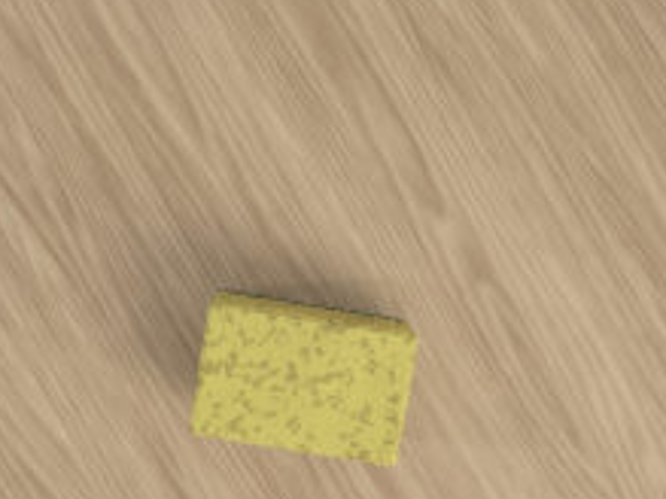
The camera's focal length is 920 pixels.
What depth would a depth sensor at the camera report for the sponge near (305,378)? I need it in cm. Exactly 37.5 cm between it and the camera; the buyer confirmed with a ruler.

37.5

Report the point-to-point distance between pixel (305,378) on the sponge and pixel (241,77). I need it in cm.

13.5

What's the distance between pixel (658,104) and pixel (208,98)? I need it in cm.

19.9

